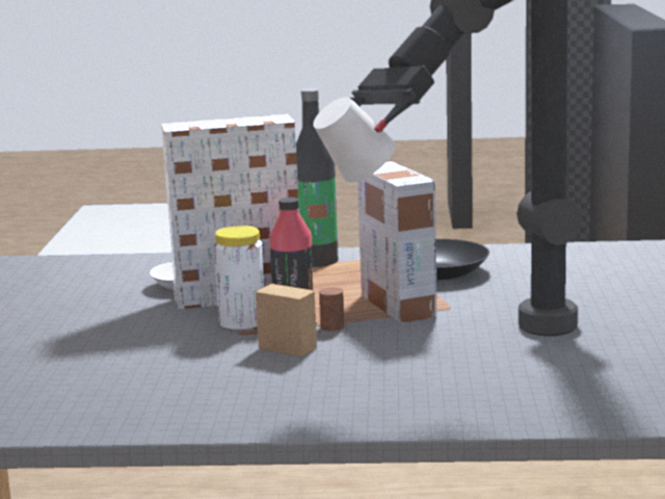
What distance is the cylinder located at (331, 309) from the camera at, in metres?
Roughly 1.9 m.
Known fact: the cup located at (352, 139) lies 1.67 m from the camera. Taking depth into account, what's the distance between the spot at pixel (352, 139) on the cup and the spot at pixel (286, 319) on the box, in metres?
0.29 m
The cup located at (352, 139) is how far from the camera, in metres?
It's 1.67 m, as stated.
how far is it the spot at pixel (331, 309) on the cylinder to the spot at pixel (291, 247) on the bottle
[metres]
0.12 m
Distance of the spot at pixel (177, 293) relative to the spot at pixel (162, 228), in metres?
I get 1.49 m.
